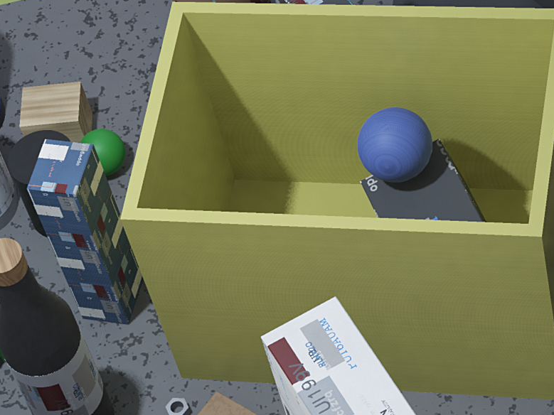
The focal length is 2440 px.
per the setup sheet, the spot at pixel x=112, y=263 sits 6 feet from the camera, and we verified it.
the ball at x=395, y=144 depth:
6 feet.
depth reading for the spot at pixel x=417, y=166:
6 feet.
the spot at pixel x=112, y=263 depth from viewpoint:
6 feet.
